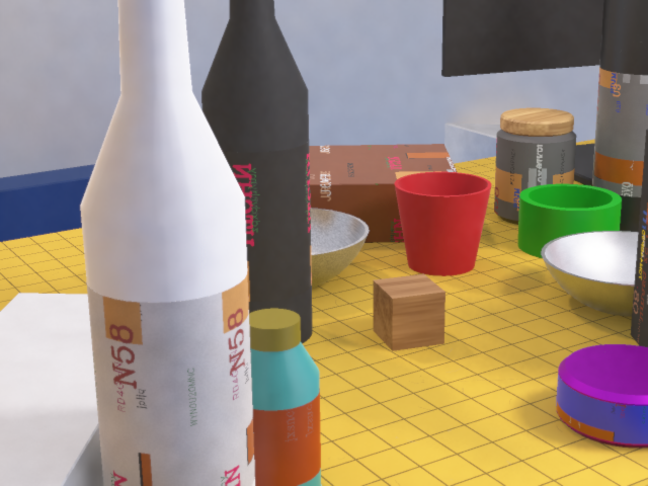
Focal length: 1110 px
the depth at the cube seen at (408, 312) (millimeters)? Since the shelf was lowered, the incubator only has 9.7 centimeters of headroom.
The cube seen at (408, 312) sits about 808 mm away.

